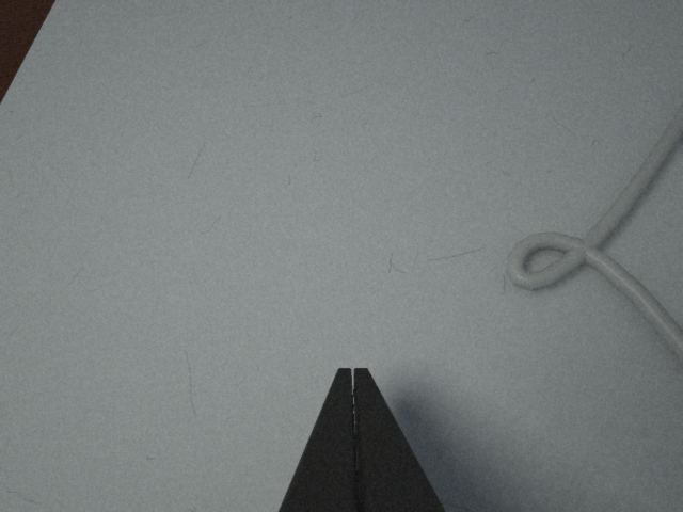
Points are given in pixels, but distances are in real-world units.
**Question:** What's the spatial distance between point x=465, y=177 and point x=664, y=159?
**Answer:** about 71 millimeters

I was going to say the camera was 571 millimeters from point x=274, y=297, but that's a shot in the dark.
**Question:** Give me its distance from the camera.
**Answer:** about 170 millimeters

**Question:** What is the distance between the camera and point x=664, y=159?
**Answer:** about 165 millimeters

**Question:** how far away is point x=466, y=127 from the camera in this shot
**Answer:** about 194 millimeters

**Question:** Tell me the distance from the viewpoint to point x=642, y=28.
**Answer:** about 205 millimeters

